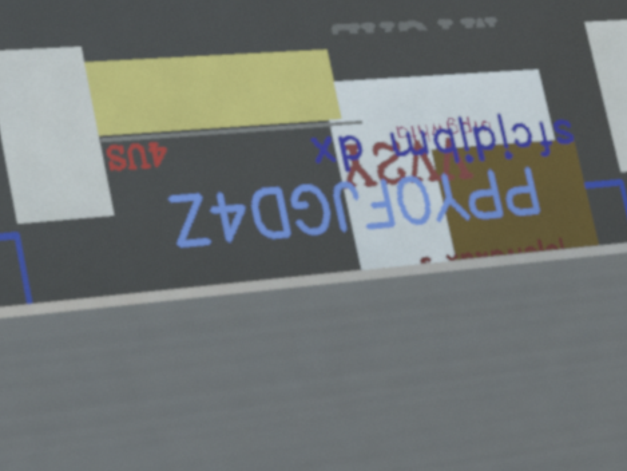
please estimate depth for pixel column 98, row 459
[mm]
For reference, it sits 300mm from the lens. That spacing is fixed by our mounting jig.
300mm

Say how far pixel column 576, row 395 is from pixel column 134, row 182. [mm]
about 204mm

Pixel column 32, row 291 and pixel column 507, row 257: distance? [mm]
about 195mm

